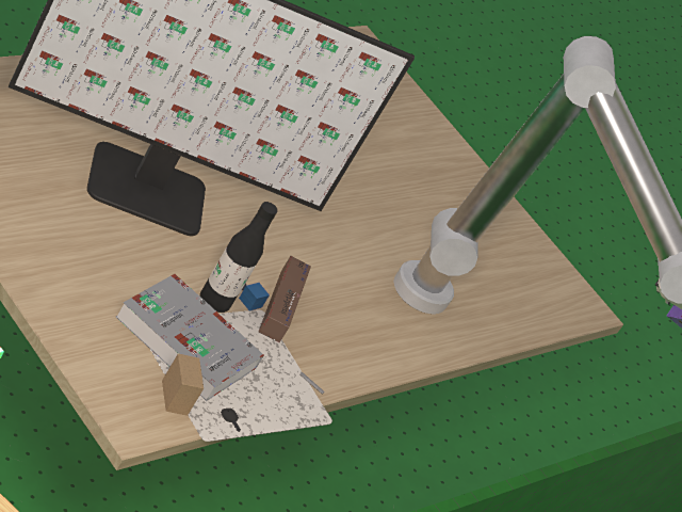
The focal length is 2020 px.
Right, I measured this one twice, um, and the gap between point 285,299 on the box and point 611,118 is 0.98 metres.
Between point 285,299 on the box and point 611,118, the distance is 0.98 metres.
